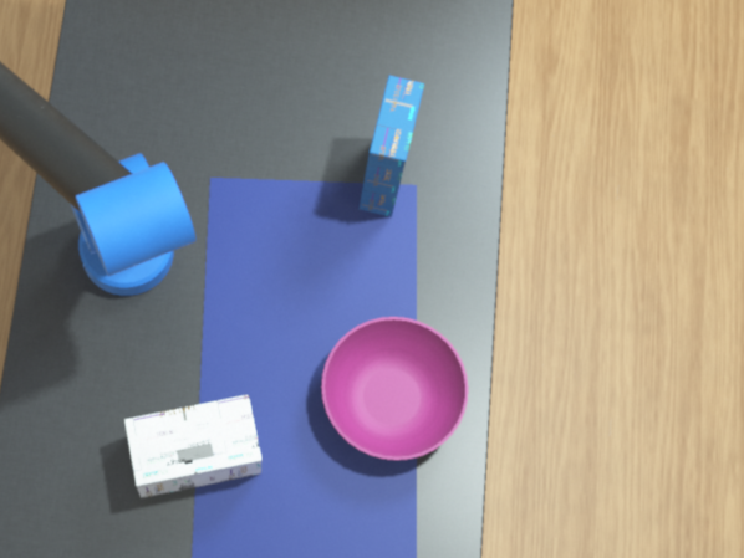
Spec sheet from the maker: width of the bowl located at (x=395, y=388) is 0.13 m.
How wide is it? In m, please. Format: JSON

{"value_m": 0.13}

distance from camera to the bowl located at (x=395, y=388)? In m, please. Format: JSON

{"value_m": 1.37}

